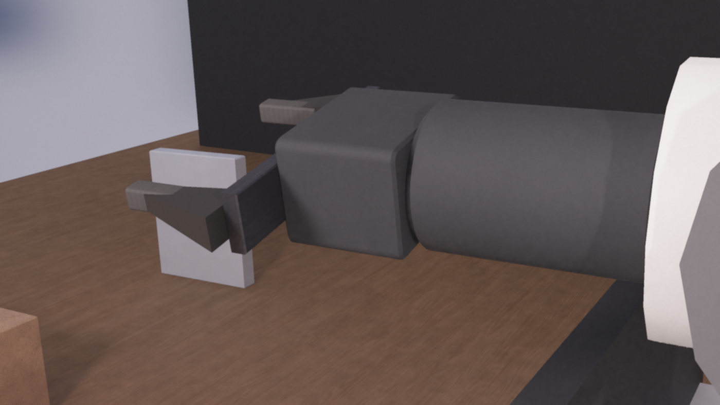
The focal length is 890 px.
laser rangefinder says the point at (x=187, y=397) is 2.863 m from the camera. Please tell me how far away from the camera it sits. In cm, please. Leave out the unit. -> 286.3
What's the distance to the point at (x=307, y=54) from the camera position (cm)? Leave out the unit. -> 604.8
